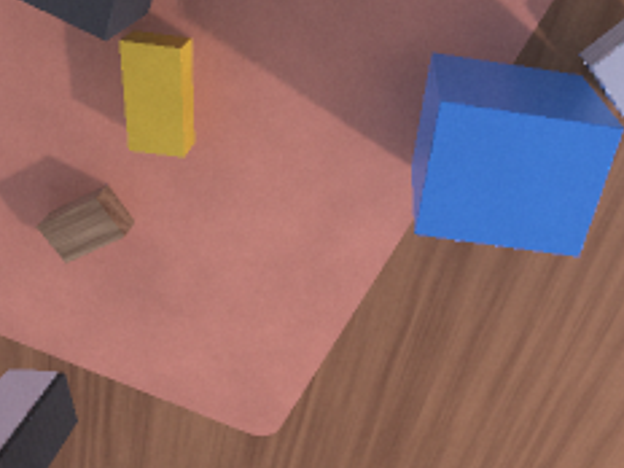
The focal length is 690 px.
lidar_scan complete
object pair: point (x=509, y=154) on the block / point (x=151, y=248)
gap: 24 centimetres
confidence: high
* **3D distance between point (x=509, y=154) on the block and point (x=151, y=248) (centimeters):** 24
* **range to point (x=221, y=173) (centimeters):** 42
